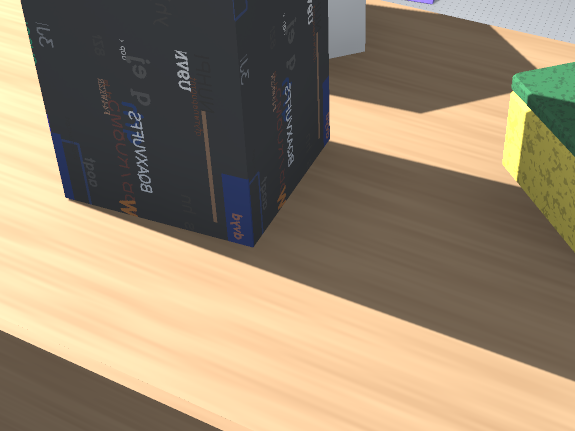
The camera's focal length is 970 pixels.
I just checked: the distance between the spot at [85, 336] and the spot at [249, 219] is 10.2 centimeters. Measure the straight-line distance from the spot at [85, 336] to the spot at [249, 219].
10.2 centimeters
